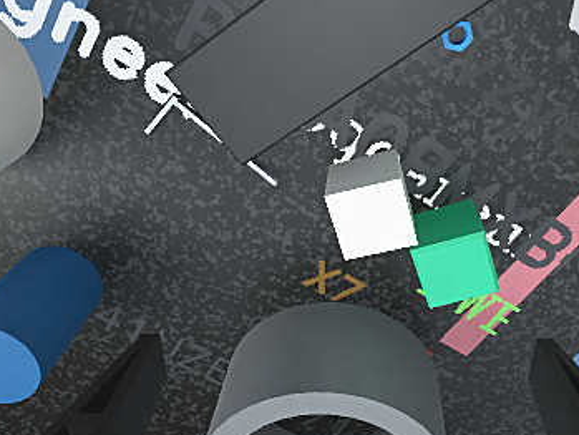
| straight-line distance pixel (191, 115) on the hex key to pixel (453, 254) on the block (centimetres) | 10.5 |
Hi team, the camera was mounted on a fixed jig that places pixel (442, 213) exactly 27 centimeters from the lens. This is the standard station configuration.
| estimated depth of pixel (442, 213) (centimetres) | 27 |
